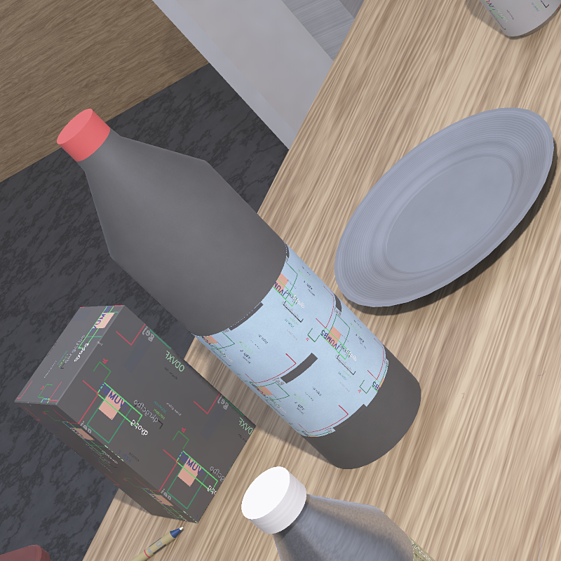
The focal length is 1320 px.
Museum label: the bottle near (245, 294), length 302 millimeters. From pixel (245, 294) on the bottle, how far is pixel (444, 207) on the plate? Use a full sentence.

A straight line from pixel (245, 294) on the bottle to pixel (444, 207) on the plate would be 280 millimeters long.

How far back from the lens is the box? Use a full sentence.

The z-distance from the camera to the box is 945 millimeters.

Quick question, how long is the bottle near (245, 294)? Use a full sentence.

Along its longest axis, the bottle near (245, 294) measures 302 millimeters.

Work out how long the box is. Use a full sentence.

The span of the box along its longest direction is 161 millimeters.

